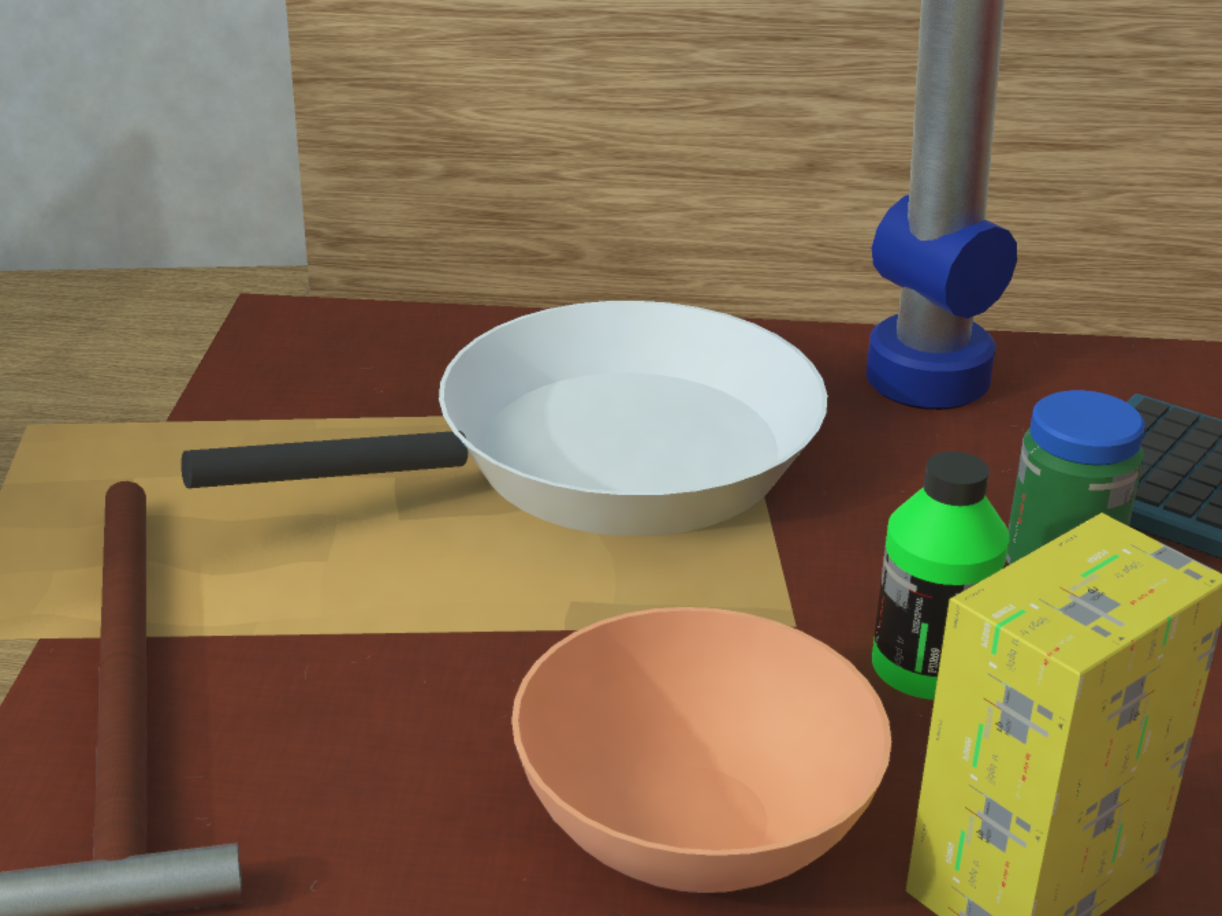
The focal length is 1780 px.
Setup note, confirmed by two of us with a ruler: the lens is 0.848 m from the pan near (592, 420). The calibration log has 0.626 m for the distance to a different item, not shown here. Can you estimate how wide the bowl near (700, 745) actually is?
0.123 m.
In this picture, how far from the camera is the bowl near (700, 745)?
0.648 m.
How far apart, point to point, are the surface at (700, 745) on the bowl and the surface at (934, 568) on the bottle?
0.106 m.
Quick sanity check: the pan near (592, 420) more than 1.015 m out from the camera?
Nope.
